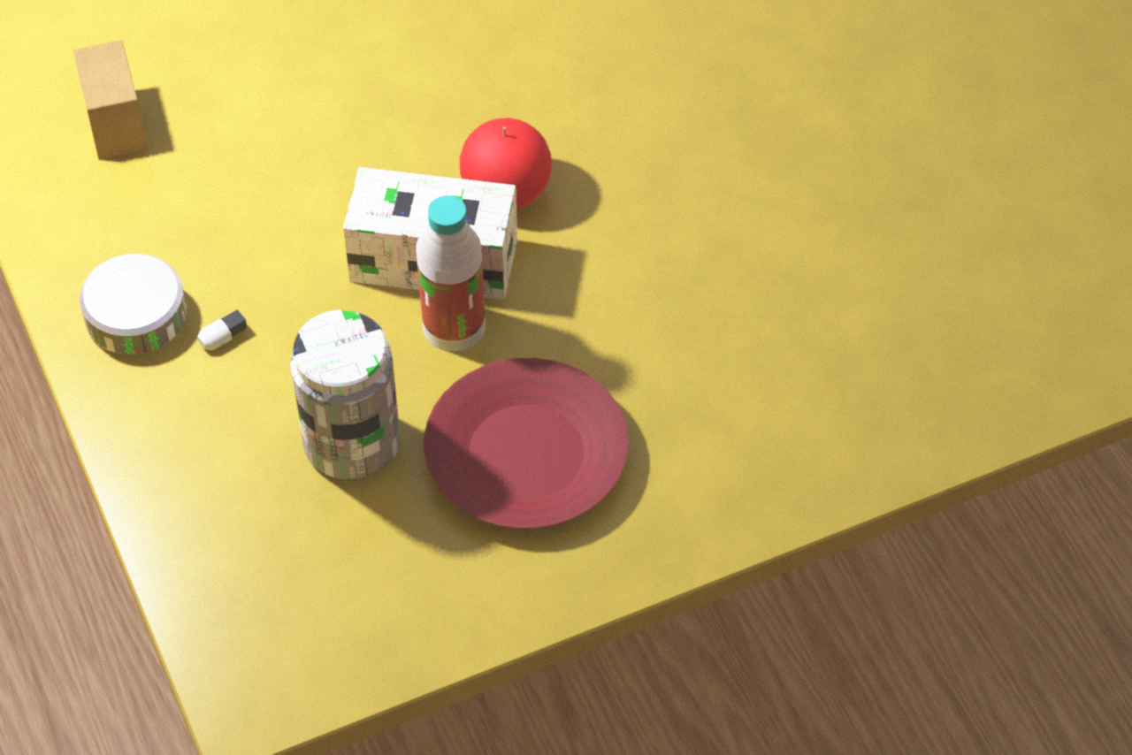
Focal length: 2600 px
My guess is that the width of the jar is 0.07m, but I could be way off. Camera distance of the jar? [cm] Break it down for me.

True size: about 7.6 cm
Edges: (297, 399), (395, 389)
Size in the image = sqrt((395 - 297)^2 + (399 - 389)^2) = 99 px
Depth = focal length * true size / size in the image = 2600 * 7.6 / 99 = 199.6 cm
